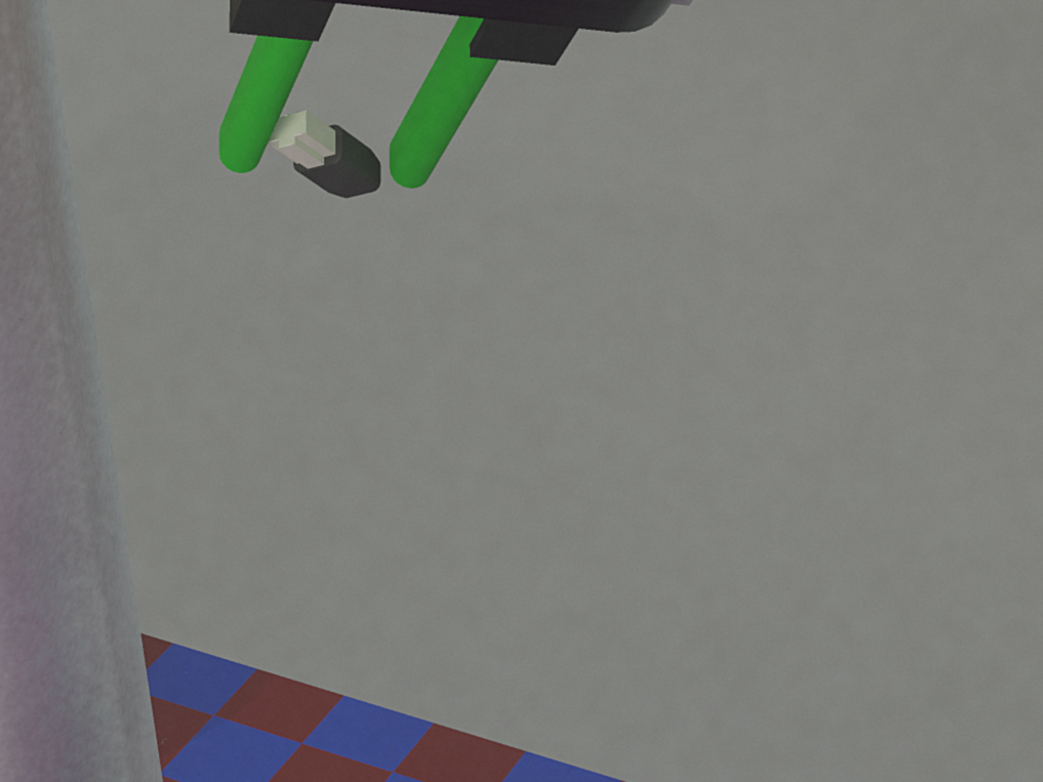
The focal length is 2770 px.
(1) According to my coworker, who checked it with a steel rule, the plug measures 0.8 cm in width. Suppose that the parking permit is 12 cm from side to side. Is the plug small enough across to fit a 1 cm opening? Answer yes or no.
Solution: yes
